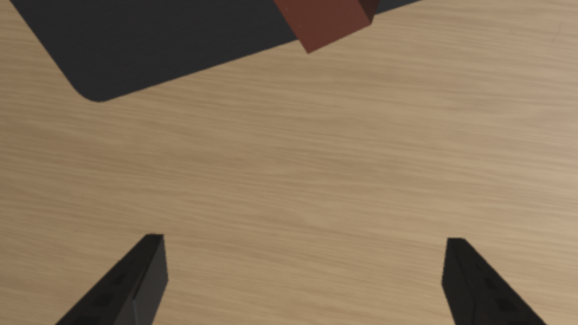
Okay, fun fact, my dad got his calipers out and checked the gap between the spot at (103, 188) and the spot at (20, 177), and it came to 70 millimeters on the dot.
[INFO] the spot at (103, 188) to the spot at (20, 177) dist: 70 millimeters
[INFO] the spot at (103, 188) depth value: 423 millimeters
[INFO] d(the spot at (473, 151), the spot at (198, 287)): 257 millimeters
